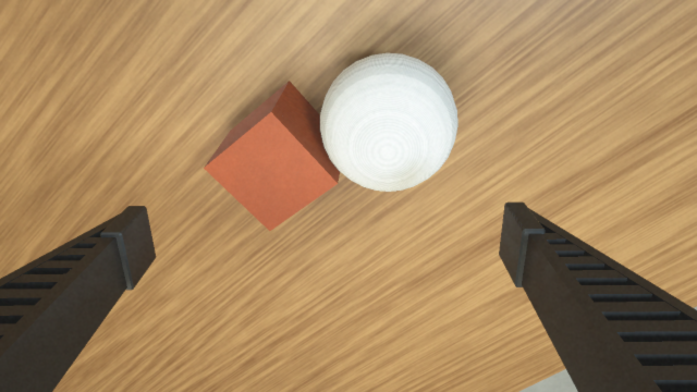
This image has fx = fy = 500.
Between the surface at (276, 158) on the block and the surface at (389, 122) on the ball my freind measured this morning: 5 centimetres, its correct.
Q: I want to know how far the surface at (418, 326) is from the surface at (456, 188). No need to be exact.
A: 9 centimetres
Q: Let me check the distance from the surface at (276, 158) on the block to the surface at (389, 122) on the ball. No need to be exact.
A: 5 centimetres
